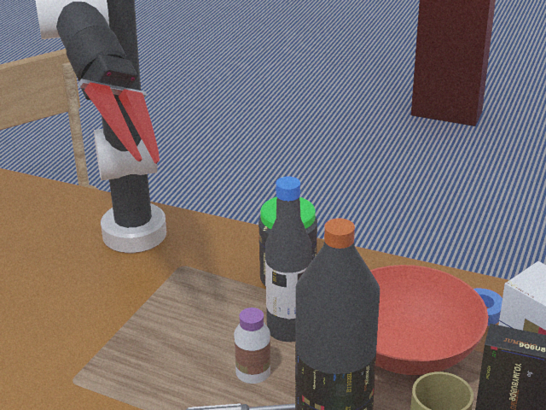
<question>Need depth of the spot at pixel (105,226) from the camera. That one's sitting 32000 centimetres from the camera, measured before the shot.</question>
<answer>32000 centimetres can't be right. It looks like about 144.3 centimetres.</answer>
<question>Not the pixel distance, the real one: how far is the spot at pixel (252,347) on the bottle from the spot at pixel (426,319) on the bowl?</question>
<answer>26.3 centimetres.</answer>
